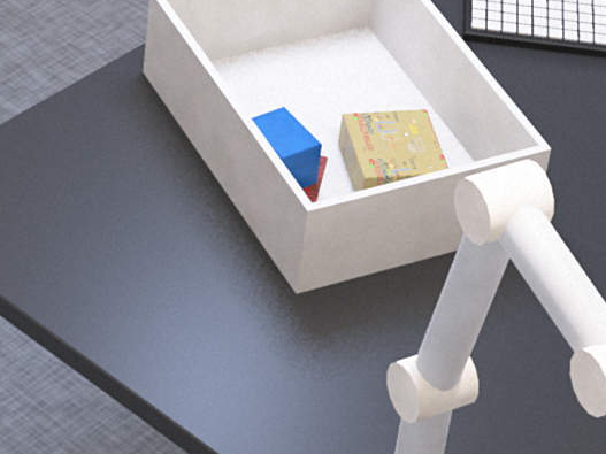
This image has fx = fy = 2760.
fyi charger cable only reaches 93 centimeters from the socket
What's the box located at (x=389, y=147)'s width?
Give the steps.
Distance from the camera ≈ 313.5 cm
Endpoints: (342, 155), (433, 131)
Span in the image = √((433 − 342)² + (155 − 131)²) = 94 px
Actual span = distance from the camera × span in the image ÷ focal length = 313.5 × 94 ÷ 2760 = 10.7 cm
